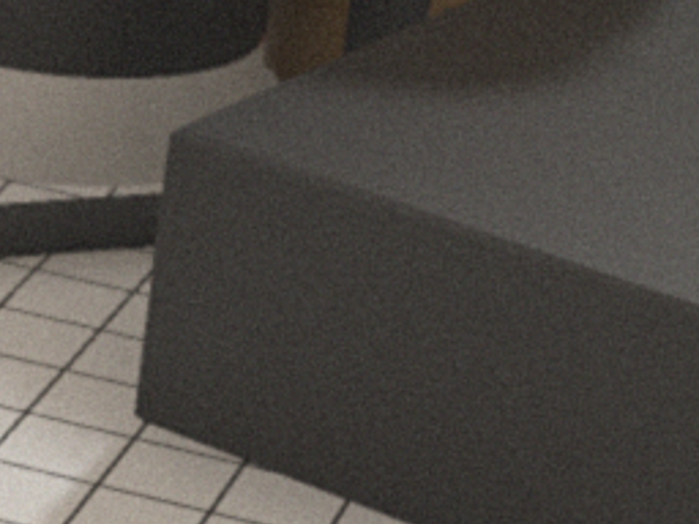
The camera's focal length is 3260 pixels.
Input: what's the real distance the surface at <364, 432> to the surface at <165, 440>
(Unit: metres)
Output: Approx. 0.025m.
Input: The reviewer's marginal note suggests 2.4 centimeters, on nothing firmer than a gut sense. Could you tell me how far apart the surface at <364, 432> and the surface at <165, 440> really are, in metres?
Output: Approx. 0.025m.
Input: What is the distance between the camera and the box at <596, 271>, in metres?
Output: Approx. 0.33m.
